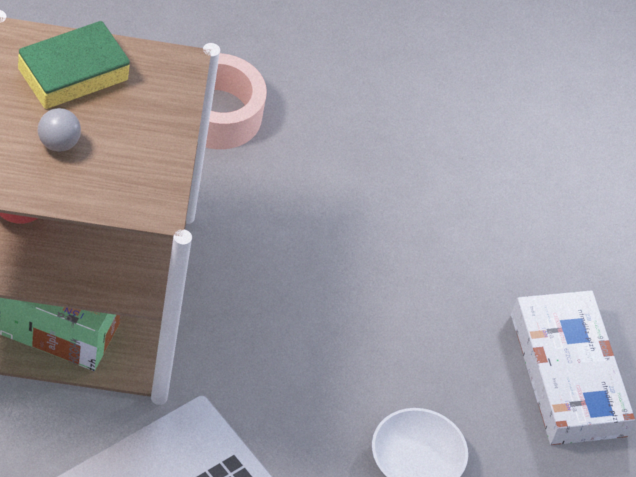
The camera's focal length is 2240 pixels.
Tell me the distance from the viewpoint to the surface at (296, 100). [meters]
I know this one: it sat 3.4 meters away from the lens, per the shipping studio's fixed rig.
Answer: According to the information above, 3.4 meters.
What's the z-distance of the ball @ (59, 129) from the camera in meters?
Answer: 2.77 meters.
